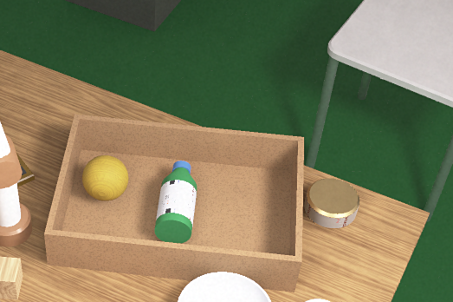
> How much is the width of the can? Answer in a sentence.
The physical width of the can comes out to 0.08 meters.
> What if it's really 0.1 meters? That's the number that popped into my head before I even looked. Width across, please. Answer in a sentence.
Width-wise, the can comes in at 0.08 meters.
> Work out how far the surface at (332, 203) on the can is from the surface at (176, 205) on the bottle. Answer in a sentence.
As the crow flies, the surface at (332, 203) on the can to the surface at (176, 205) on the bottle is 0.25 meters.
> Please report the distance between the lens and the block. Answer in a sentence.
The block sits 1.33 meters from the camera.
